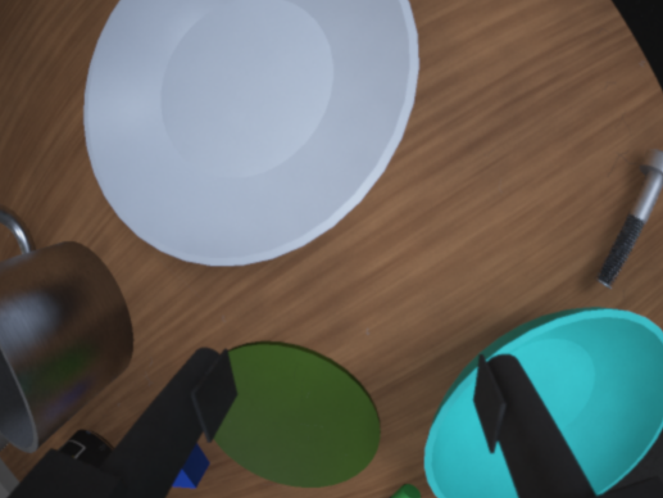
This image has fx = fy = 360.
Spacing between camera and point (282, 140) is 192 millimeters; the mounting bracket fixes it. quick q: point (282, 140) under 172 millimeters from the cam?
No.
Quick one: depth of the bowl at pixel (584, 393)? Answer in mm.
194 millimeters.
